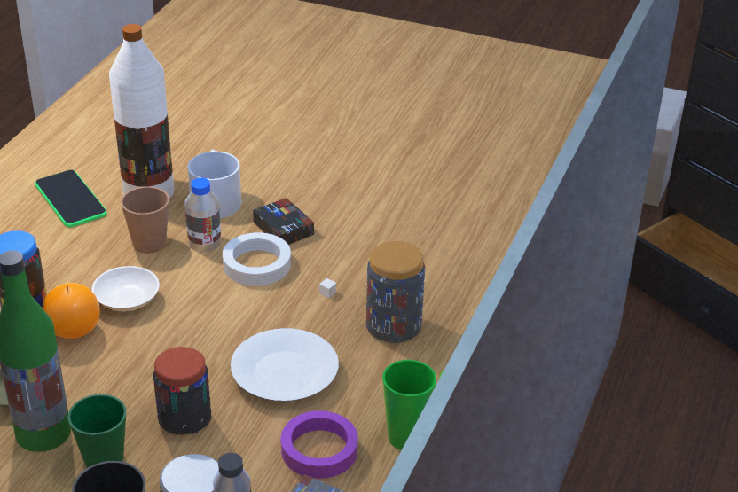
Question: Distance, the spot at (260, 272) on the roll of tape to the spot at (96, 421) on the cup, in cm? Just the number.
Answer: 40

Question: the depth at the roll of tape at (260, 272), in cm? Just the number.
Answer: 204

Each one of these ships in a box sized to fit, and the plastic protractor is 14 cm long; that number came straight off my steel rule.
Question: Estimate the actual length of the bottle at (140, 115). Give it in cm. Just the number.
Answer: 28

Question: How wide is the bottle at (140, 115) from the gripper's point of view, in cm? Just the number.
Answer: 9

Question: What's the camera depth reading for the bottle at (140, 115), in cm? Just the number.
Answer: 211

